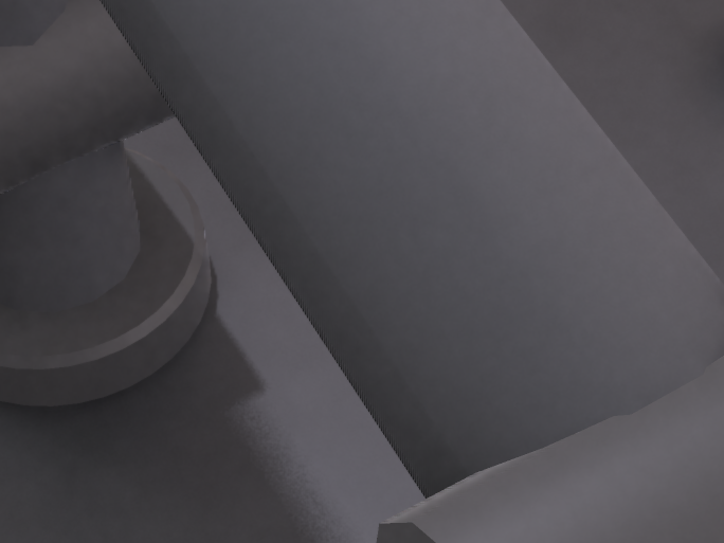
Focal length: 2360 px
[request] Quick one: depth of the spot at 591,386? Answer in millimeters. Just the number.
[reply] 471
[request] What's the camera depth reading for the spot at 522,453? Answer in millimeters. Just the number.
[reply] 473
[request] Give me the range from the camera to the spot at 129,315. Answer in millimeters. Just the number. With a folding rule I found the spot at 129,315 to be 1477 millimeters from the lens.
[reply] 1477
